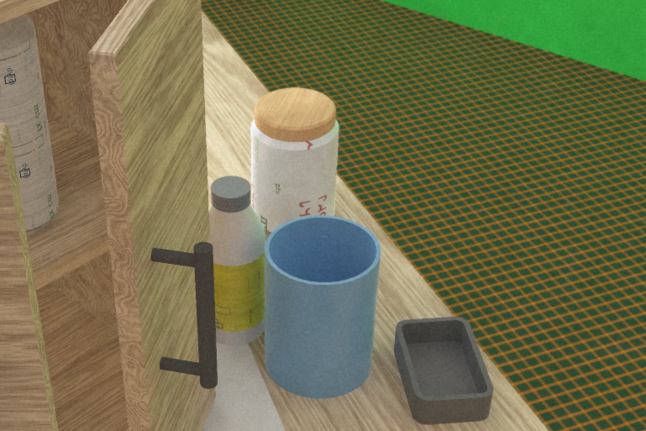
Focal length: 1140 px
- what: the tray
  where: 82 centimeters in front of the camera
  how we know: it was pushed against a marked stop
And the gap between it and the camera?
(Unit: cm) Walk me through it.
Distance from the camera ≈ 82.0 cm (from the question)
So the depth is 82.0 cm.
